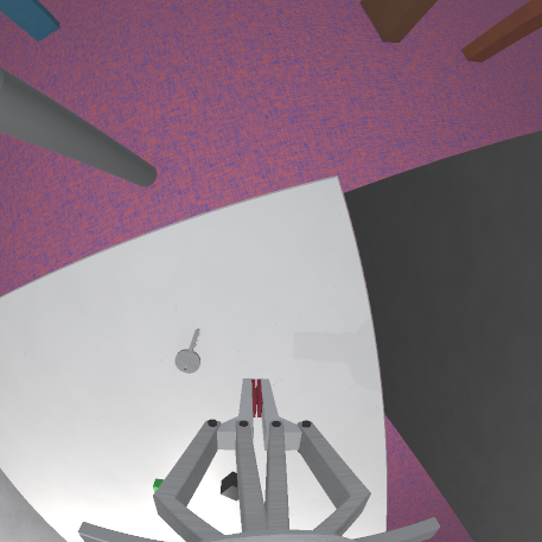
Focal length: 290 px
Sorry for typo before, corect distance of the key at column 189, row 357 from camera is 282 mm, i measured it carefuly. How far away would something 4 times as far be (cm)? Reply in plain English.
Going by the figure you gave, it's 112.8 cm.
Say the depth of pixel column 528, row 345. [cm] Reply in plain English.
33.3 cm from the camera.
